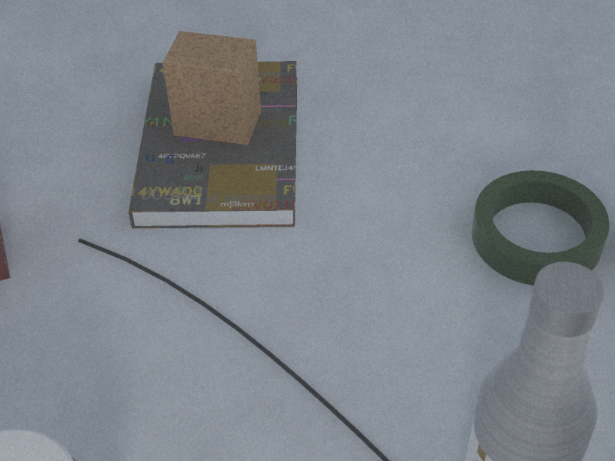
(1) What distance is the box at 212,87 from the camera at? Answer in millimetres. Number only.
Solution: 780
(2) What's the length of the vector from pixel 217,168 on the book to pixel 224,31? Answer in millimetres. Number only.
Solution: 219
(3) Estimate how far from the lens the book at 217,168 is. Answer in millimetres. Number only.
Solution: 800
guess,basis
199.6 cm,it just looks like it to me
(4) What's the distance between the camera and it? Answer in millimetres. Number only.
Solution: 800
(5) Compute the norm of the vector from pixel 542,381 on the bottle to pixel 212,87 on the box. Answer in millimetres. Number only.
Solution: 412
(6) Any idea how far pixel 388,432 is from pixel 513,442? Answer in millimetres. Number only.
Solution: 176
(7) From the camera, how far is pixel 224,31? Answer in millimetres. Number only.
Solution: 964
